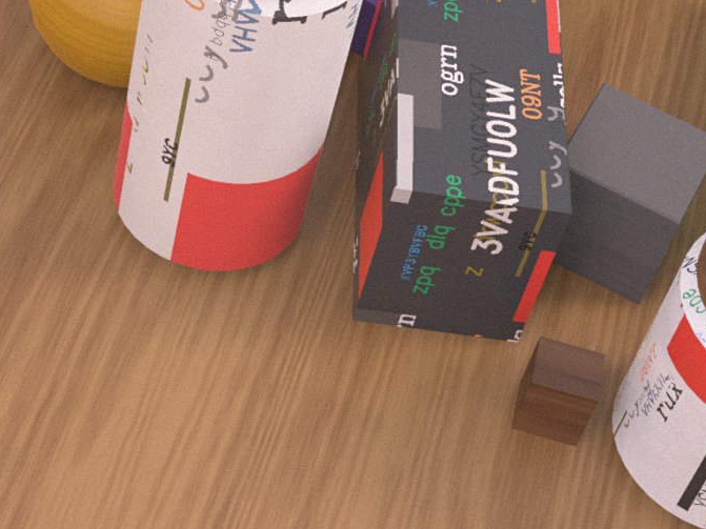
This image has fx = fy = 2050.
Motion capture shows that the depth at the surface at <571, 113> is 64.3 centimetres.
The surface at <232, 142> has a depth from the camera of 52.9 centimetres.
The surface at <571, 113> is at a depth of 64.3 centimetres.
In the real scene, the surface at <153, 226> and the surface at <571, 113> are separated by 15.2 centimetres, point to point.
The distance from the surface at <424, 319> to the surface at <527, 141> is 6 centimetres.
